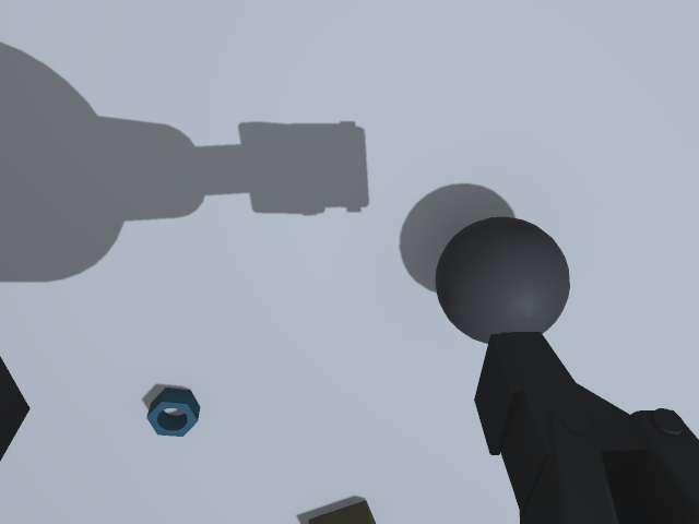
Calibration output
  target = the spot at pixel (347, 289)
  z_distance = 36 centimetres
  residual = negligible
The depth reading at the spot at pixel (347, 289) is 36 centimetres.
